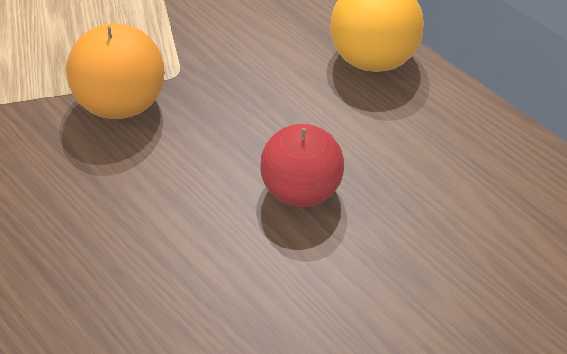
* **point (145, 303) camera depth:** 67 cm
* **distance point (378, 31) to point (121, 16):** 24 cm
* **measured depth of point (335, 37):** 80 cm
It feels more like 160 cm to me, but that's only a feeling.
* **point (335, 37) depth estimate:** 80 cm
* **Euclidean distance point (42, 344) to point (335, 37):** 34 cm
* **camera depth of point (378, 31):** 78 cm
